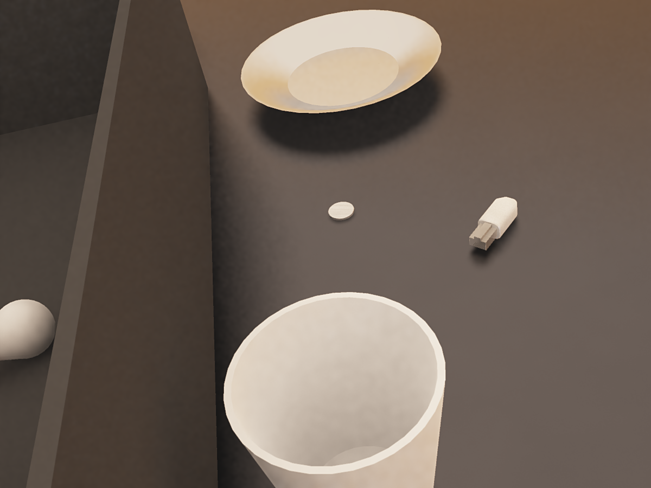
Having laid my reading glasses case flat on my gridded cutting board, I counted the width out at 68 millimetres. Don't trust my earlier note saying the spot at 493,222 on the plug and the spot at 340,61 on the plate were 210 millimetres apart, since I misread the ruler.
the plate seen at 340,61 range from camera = 678 millimetres.
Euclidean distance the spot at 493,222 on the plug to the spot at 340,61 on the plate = 273 millimetres.
